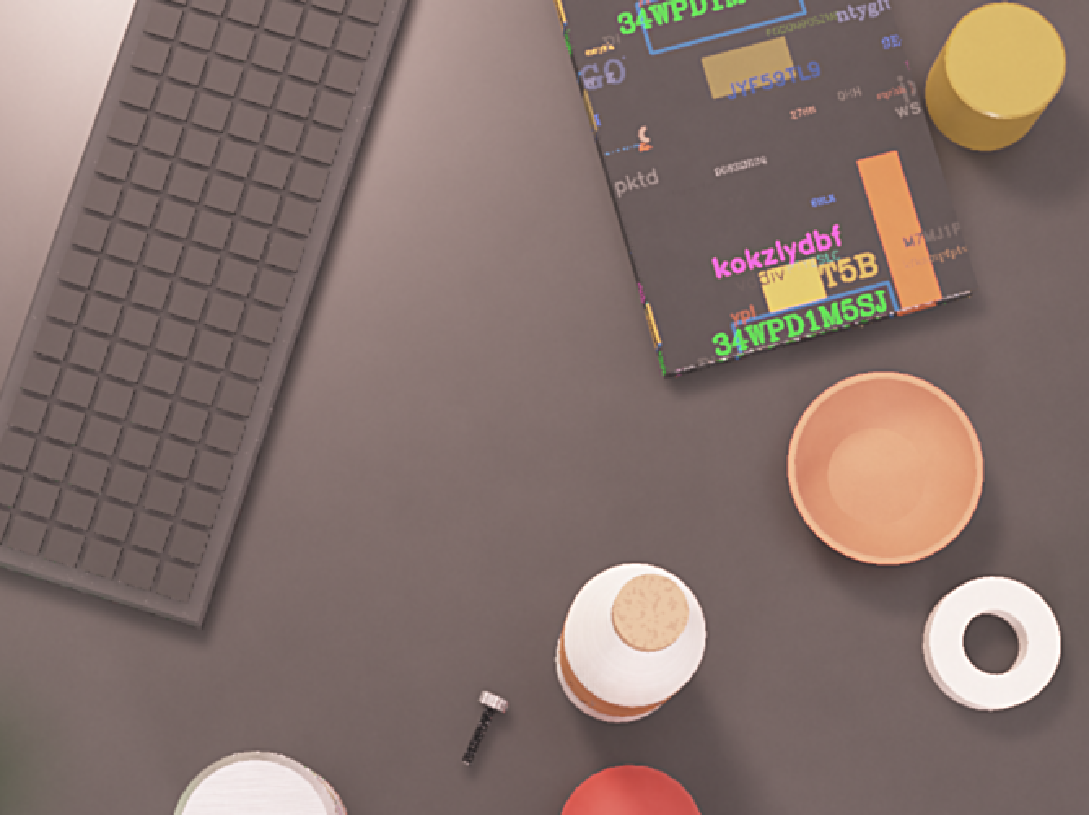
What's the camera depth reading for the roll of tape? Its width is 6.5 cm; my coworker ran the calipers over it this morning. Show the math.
Actual size ≈ 6.5 cm (your figure)
Endpoints: (927, 665), (1055, 622)
Apparent size = √((1055 − 927)² + (665 − 622)²) = 135 px
Focal length ≈ 2470 px
Depth = focal length × actual size / apparent size = 2470 × 6.5 / 135 = 118.9 cm
